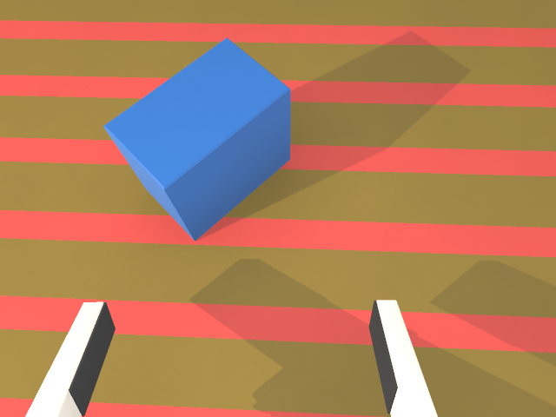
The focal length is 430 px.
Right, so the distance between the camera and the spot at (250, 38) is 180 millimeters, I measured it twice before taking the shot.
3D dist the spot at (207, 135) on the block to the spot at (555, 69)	144 millimeters
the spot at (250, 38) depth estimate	180 millimeters
